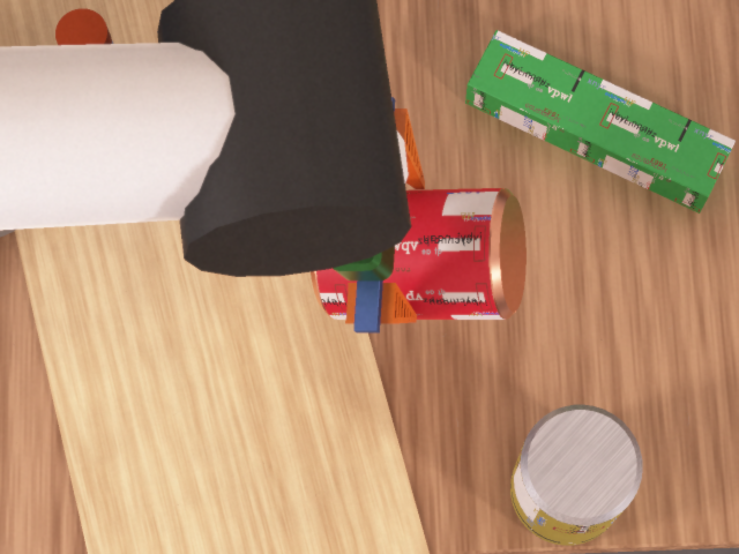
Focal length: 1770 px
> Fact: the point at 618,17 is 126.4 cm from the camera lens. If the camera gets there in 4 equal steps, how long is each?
It works out to 31.6 cm.
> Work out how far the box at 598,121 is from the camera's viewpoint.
It's 120.3 cm away.
